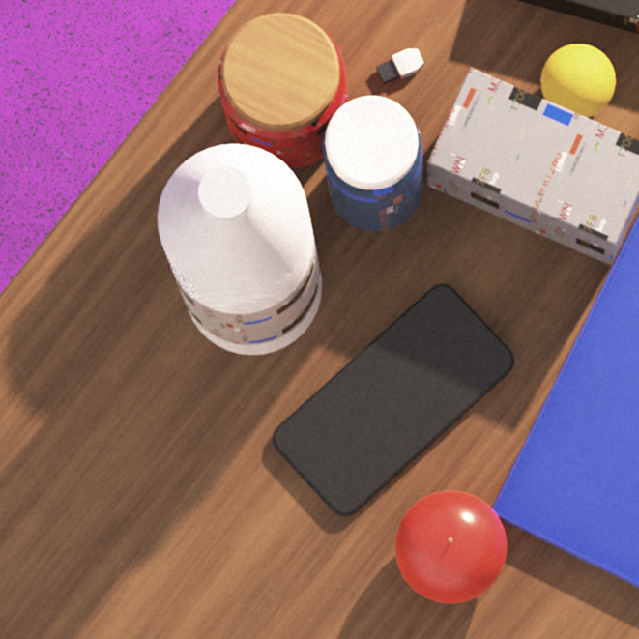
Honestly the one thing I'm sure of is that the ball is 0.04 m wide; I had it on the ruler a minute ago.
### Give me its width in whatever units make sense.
0.04 m

